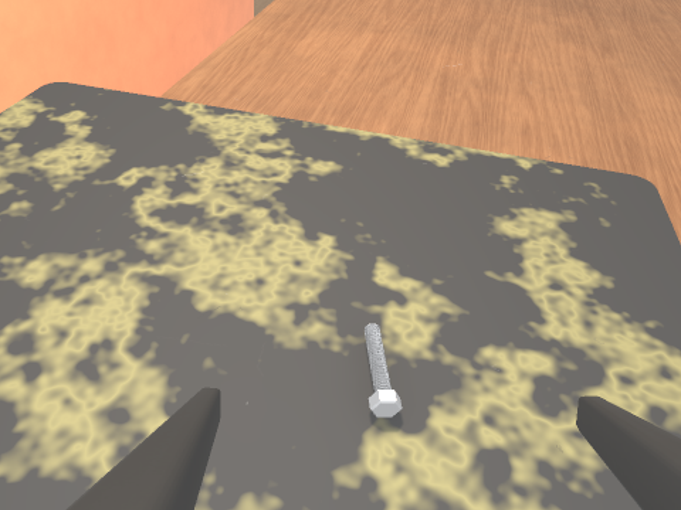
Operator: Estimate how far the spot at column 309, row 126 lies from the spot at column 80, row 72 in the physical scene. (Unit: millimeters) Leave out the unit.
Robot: 586
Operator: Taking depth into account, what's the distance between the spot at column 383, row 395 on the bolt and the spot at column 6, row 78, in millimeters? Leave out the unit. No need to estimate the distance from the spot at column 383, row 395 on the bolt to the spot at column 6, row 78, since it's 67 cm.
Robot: 670
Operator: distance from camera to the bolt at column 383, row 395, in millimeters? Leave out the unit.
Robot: 189
